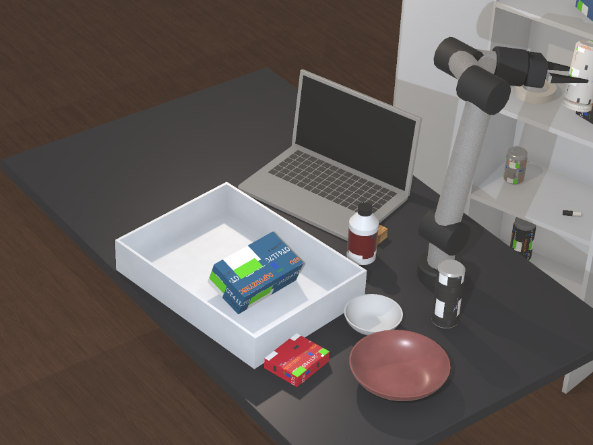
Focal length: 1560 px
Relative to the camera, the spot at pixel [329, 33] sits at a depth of 5.75 m.
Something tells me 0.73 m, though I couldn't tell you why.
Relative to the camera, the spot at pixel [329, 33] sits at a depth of 5.75 m.
